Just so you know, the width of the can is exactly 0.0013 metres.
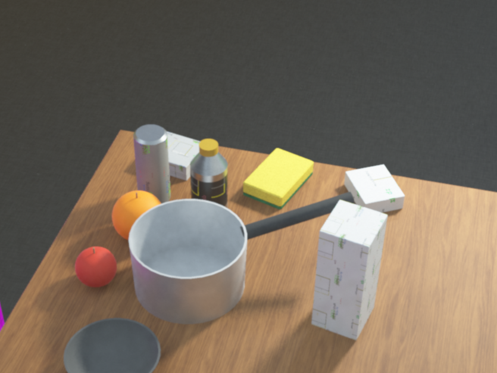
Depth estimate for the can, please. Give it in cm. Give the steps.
0.0013 metres can't be right, so I'll go by the picture.
Real span ≈ 5.1 cm
Opposite edges: (136, 165), (168, 163)
Apparent span = √((168 − 136)² + (165 − 163)²) = 32 px
Focal length ≈ 960 px
Distance from the camera = focal length × real span ÷ apparent span = 960 × 5.1 ÷ 32 = 153.0 cm
